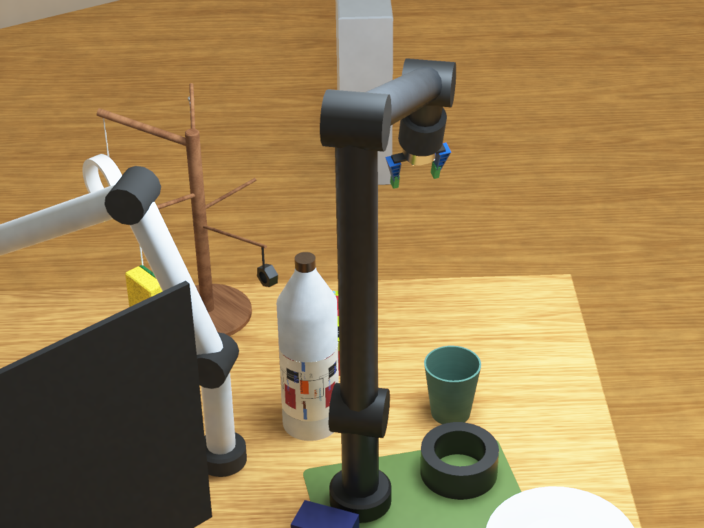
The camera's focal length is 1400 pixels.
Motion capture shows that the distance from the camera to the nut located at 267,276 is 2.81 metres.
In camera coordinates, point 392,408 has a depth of 2.82 metres.
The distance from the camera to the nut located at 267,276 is 2.81 metres.
